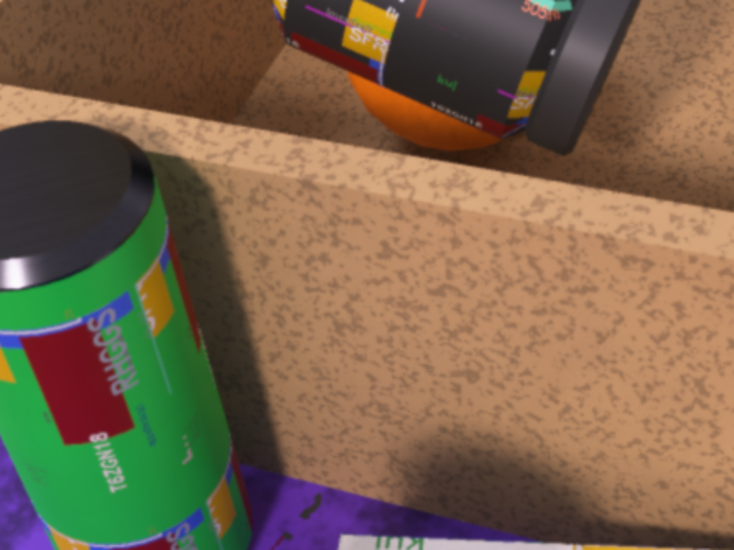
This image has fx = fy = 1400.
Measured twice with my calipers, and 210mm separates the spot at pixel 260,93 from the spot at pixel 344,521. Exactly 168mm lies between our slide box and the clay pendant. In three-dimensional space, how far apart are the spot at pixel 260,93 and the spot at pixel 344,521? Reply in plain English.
Straight-line distance, the spot at pixel 260,93 to the spot at pixel 344,521: 210mm.

